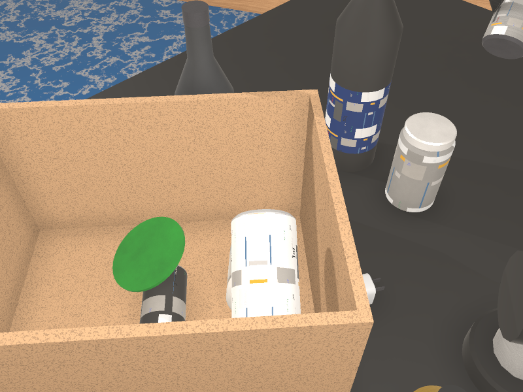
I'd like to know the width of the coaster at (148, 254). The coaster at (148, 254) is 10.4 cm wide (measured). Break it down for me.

Physical size: about 10.4 cm (given)
So the width is 10.4 cm.
